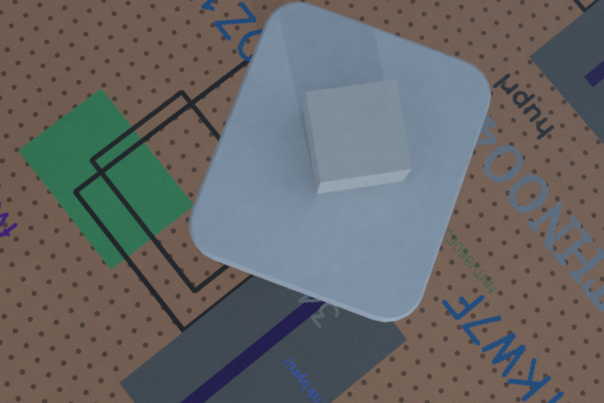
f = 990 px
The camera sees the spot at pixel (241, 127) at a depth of 0.33m.
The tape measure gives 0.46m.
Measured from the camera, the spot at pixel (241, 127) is 0.46m away.
